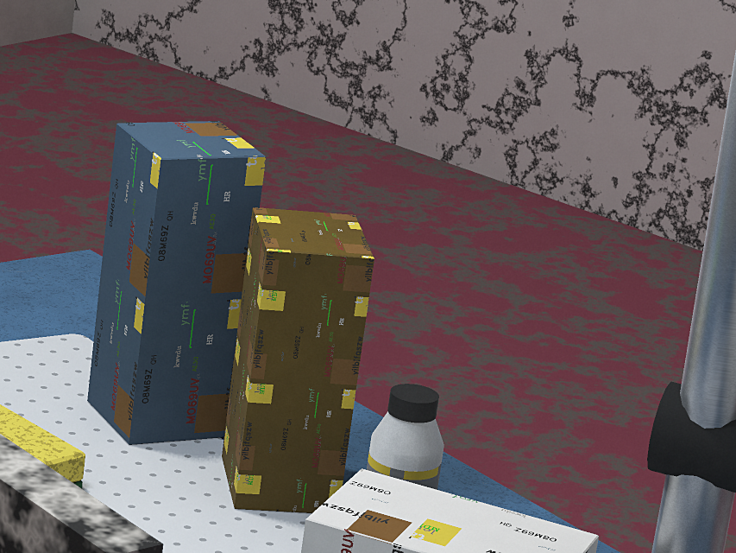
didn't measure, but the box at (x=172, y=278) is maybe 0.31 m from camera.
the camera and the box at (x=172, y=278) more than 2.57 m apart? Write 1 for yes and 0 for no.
0
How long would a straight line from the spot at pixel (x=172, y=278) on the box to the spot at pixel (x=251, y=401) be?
0.11 m
